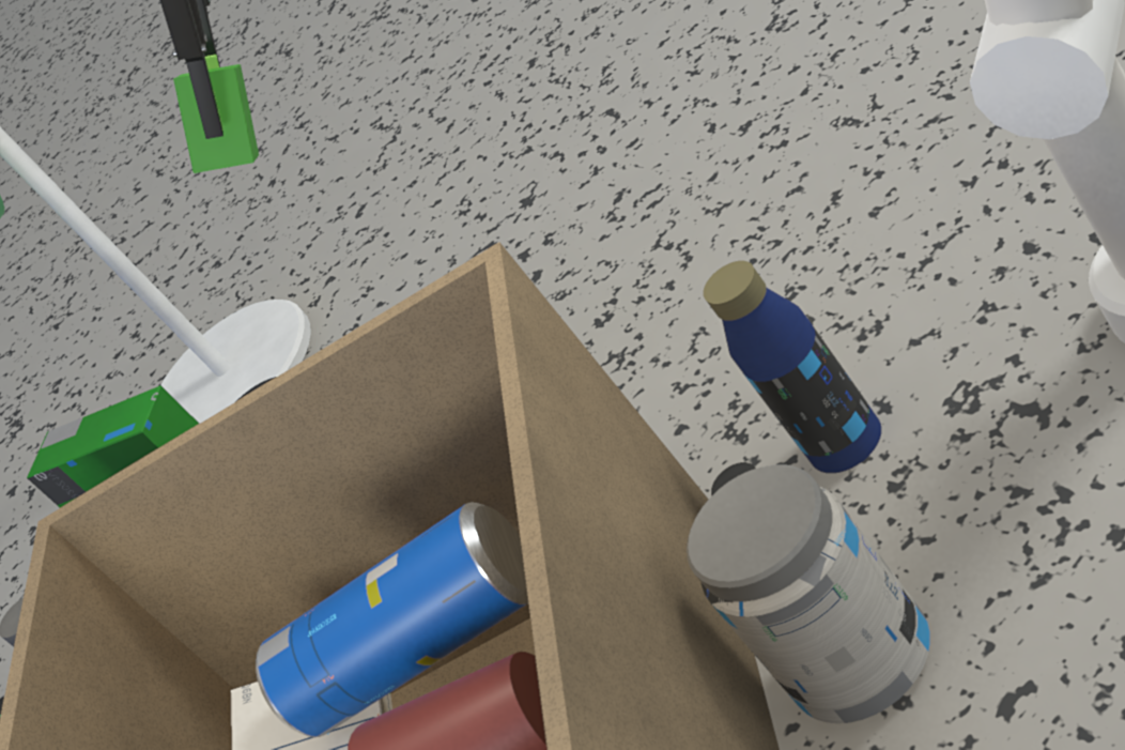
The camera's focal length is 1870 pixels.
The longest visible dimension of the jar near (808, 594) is 5.1 inches.
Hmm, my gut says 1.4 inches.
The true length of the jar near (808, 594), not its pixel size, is 5.1 inches.
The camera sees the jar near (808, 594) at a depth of 32.7 inches.
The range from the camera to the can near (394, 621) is 33.2 inches.
